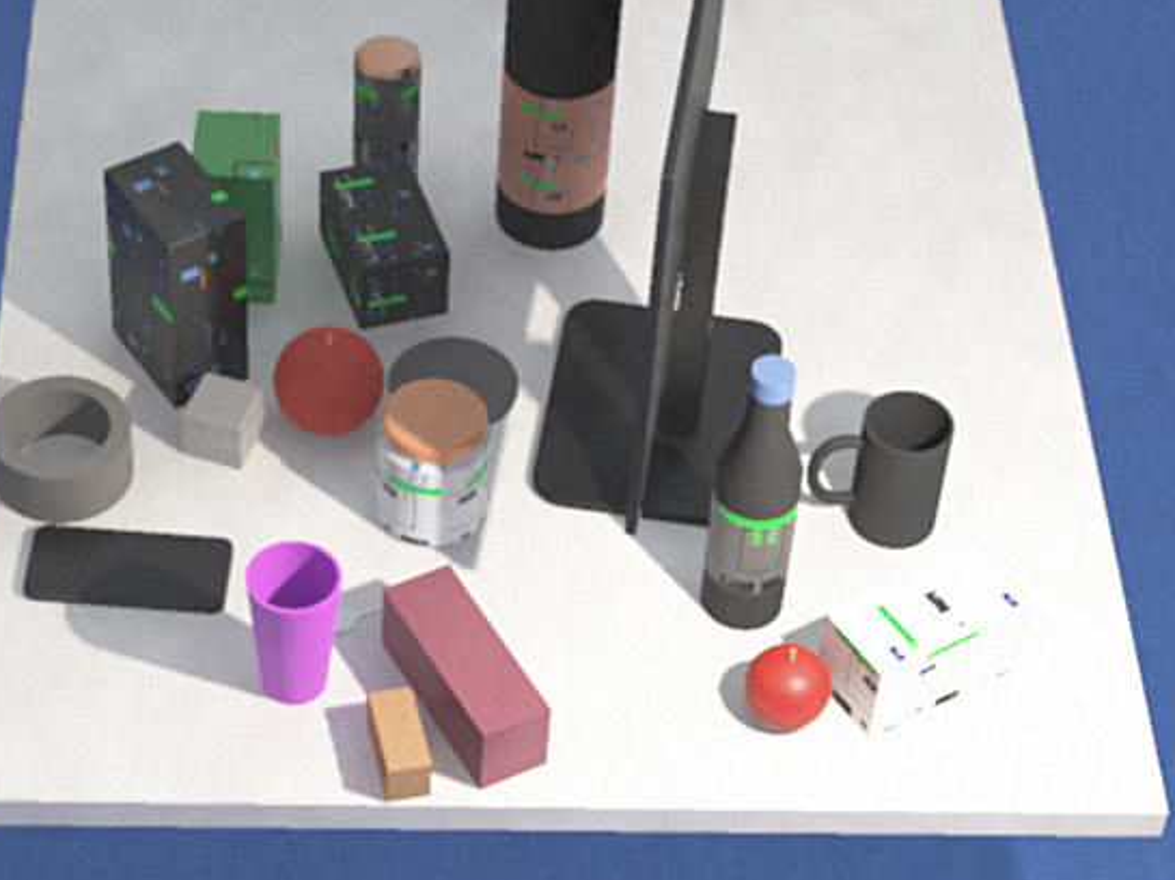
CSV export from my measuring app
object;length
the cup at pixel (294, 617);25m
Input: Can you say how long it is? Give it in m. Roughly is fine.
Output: It looks closer to 0.1m, so I'd double-check that 25m.
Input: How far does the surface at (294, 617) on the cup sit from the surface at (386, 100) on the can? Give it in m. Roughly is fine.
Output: 0.5m
